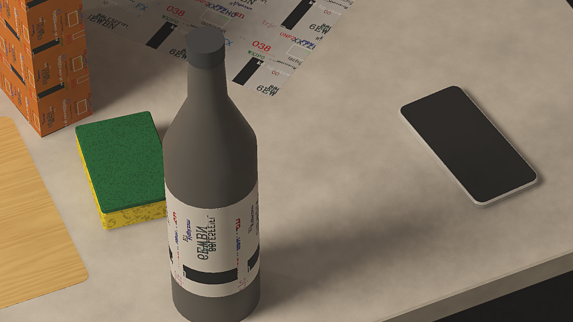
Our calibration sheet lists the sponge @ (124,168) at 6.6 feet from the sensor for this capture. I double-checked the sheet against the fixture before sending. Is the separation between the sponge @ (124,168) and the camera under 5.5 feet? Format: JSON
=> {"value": false}
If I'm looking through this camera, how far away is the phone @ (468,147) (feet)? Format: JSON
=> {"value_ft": 6.7}
